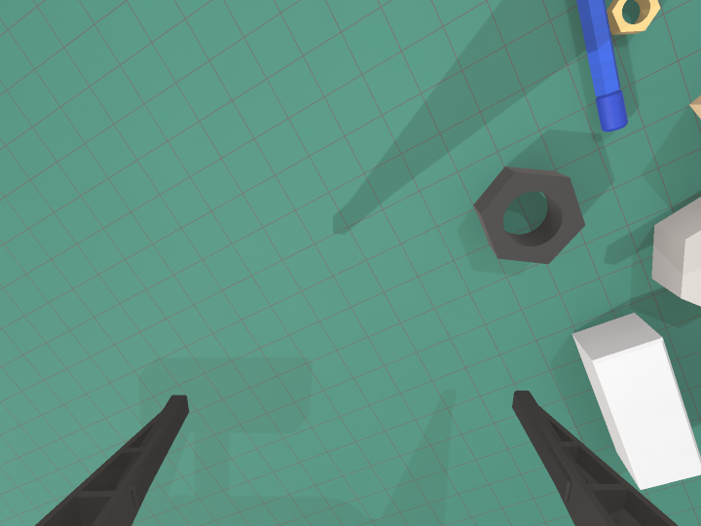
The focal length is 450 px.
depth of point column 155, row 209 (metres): 0.194
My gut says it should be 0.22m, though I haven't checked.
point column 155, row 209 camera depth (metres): 0.194
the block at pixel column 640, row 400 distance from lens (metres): 0.172
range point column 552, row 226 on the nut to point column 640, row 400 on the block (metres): 0.076
